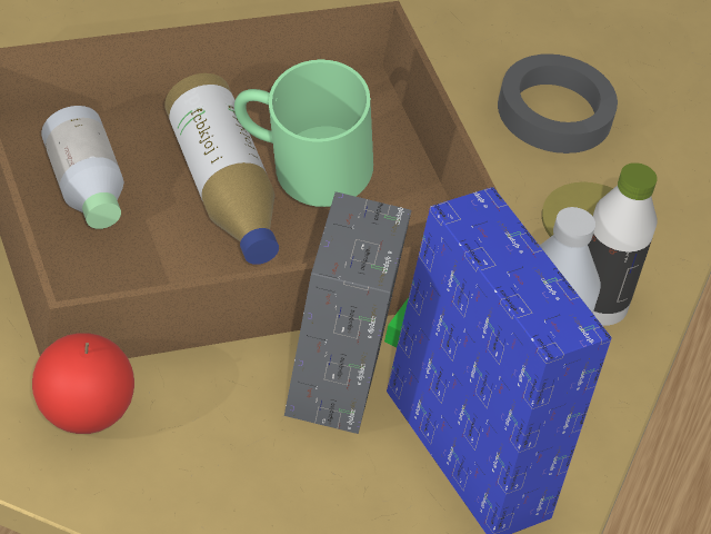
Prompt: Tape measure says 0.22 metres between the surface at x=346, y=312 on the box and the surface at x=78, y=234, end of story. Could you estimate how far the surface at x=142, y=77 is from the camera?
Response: 1.52 metres

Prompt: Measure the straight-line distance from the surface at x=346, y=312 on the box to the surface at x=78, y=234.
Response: 0.22 metres

